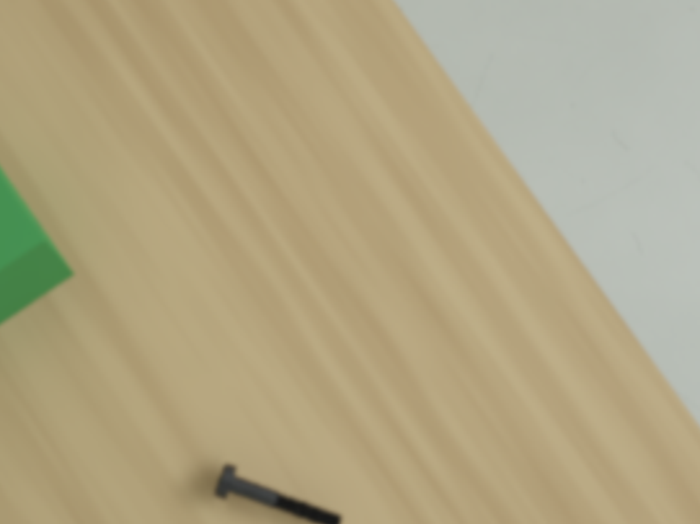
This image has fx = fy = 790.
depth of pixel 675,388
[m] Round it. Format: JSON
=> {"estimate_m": 0.23}
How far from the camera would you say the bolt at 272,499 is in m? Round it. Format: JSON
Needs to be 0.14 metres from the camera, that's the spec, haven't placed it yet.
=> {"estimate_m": 0.2}
